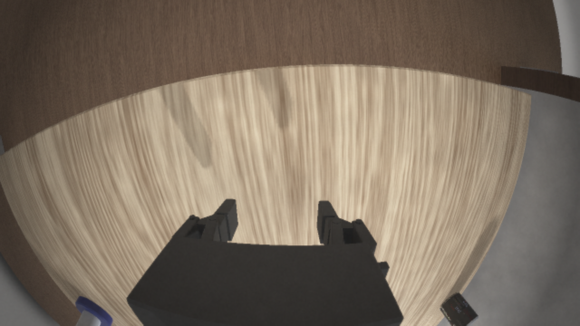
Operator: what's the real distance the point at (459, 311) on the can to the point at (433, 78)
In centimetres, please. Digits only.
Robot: 57
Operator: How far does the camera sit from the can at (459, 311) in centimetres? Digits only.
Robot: 32
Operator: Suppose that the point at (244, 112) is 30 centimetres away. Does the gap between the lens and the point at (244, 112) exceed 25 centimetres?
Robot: yes
